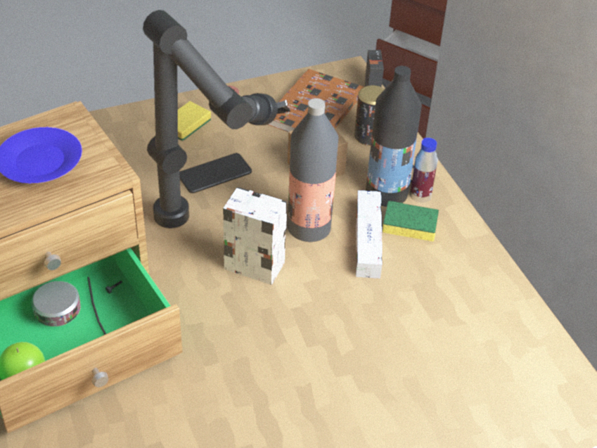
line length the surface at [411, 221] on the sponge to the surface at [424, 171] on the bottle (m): 0.11
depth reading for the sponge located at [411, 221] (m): 1.91
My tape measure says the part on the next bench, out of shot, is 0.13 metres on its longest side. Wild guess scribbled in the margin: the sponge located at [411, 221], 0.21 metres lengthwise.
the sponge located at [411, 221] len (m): 0.1
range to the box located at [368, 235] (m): 1.86
